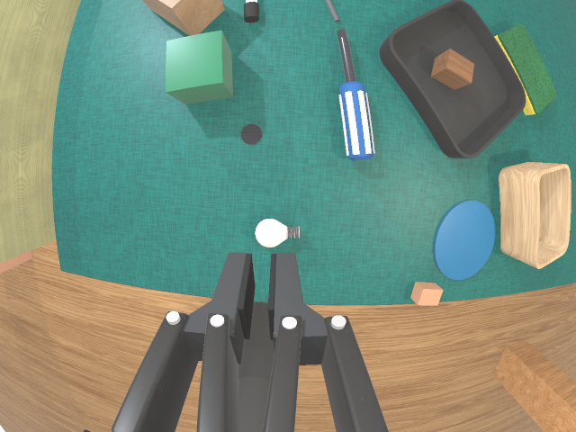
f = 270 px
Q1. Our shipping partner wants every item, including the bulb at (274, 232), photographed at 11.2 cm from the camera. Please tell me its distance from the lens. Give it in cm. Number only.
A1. 23.7

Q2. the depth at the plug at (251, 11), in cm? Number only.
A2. 20.9

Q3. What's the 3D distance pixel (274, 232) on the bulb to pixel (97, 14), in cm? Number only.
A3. 35

